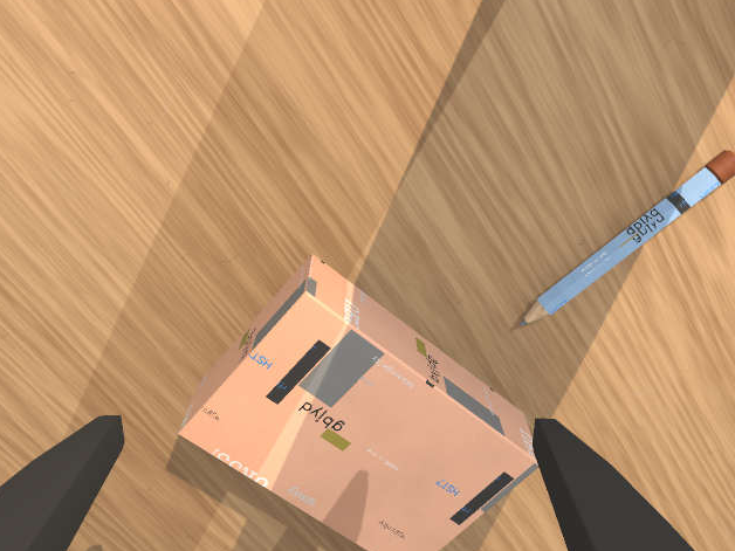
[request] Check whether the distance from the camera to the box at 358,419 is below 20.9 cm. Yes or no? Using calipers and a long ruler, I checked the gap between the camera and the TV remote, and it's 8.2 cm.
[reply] no
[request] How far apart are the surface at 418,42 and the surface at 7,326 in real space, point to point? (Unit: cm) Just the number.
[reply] 19.6
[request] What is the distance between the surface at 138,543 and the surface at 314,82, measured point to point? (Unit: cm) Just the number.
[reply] 23.2
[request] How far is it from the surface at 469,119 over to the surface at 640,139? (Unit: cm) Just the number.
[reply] 6.3
